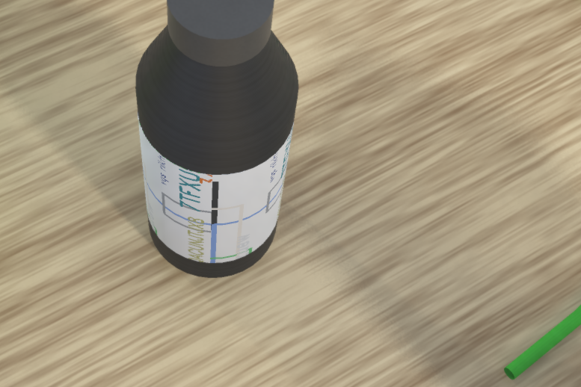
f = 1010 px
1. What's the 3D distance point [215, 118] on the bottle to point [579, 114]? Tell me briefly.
About 0.21m apart.
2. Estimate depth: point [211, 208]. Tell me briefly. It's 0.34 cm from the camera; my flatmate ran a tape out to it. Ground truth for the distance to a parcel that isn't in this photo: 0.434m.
Roughly 0.342m. The 0.34 cm figure must have the wrong number or unit.
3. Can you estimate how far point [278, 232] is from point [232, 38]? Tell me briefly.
They're about 0.145m apart.
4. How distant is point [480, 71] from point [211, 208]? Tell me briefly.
About 0.169m apart.
